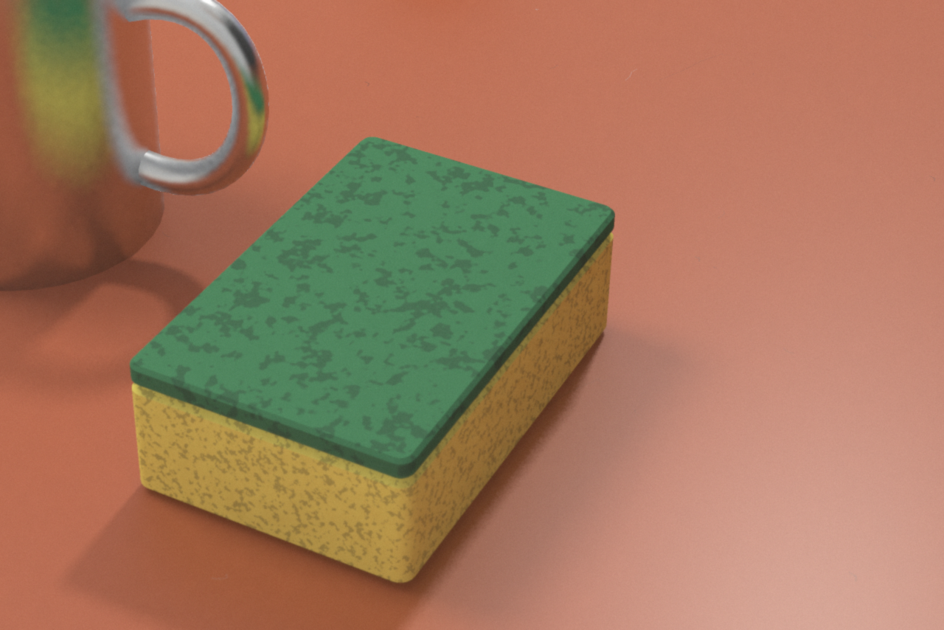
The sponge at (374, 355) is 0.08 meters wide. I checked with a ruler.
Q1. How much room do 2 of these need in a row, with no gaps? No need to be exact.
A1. 0.16 meters.

